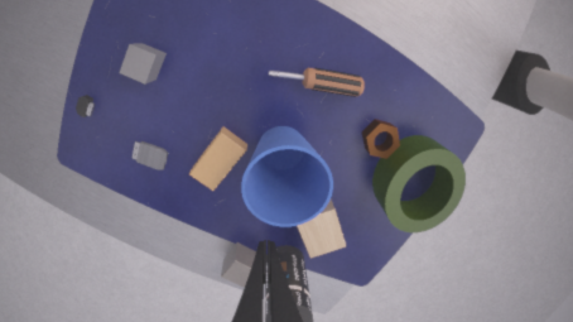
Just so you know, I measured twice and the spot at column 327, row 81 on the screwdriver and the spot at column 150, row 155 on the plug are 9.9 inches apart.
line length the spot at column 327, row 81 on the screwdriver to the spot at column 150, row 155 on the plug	9.9 inches
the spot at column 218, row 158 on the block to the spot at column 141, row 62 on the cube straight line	6 inches
